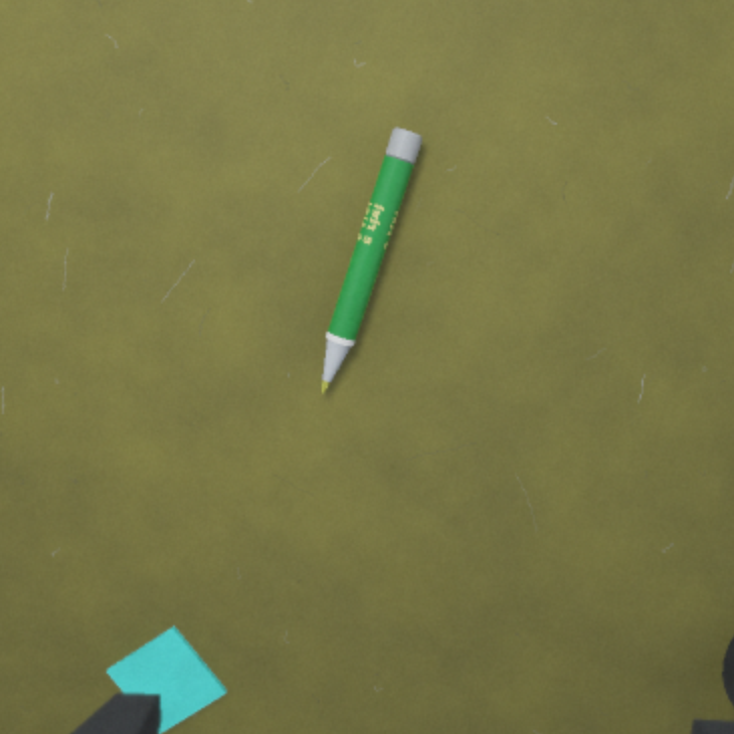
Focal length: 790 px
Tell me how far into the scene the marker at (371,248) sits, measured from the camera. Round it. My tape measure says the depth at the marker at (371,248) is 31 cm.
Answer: 31 cm
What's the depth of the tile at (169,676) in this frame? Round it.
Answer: 37 cm
